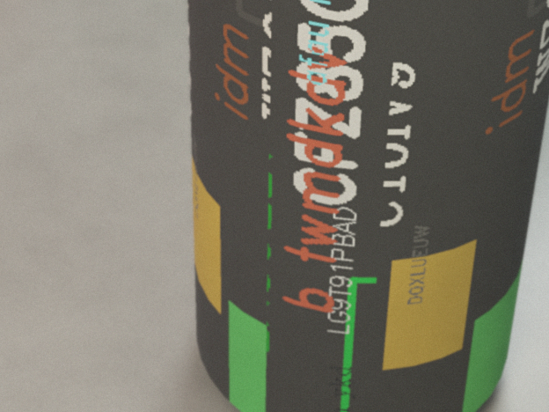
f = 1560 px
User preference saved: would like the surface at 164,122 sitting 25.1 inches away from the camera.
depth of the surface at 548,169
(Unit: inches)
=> 15.9 inches
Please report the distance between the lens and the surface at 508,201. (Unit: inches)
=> 11.6 inches
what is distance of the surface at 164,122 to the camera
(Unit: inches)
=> 16.4 inches
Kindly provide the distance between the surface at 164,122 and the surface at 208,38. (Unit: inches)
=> 5.5 inches
